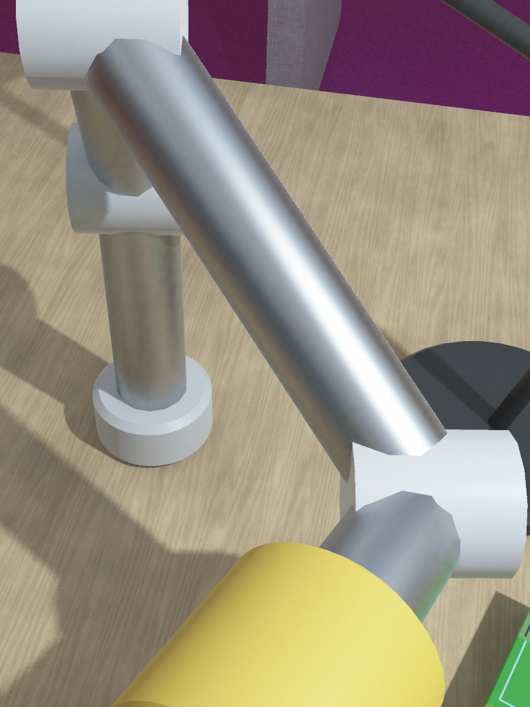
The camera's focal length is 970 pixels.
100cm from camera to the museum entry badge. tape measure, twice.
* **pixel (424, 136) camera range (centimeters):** 83
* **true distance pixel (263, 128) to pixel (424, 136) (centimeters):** 14
